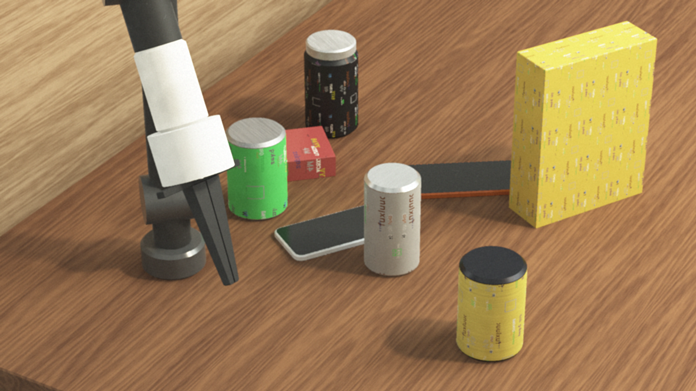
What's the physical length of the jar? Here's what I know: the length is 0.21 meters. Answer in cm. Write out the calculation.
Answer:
Real size = 21.0 cm, as given
So the length is 21.0 cm.
